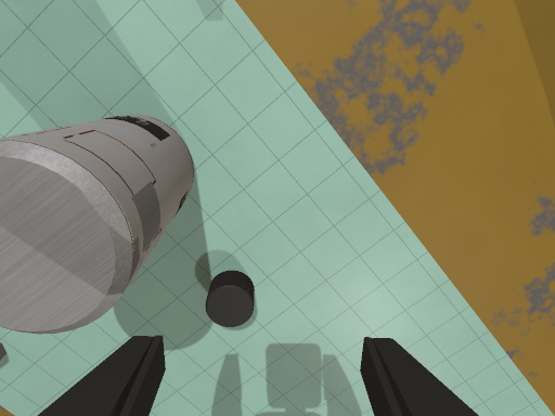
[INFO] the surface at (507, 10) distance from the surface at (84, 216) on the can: 10 inches
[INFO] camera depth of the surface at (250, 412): 11 inches
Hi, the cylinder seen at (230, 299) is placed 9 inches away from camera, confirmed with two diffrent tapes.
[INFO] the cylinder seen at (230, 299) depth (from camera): 9 inches
